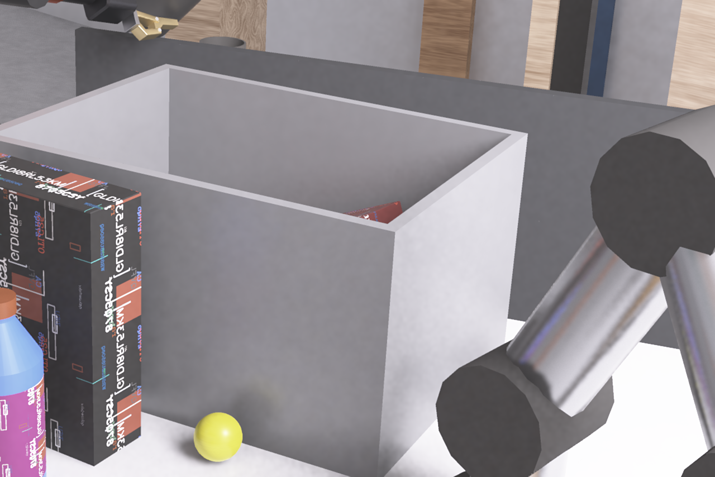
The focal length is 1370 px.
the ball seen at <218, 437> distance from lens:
43.3 inches
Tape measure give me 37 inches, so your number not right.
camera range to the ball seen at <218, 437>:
37 inches
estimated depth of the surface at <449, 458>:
38.6 inches
